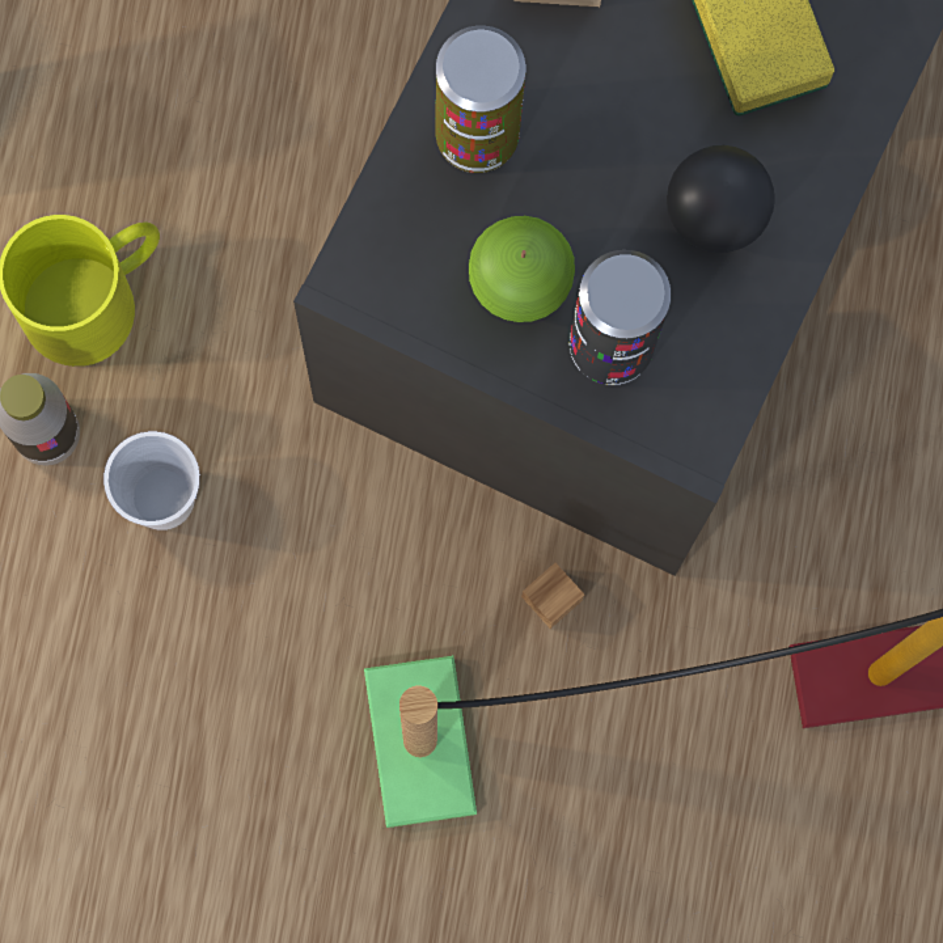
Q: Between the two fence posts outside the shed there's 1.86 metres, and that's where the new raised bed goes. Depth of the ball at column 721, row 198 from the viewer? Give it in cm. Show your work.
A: Actual size ≈ 6.6 cm
Endpoints: (667, 199), (774, 199)
Size in pixels = 774 − 667 = 107 px
Focal length ≈ 2810 px
Depth = focal length × actual size ÷ size in pixels = 2810 × 6.6 ÷ 107 = 173.3 cm
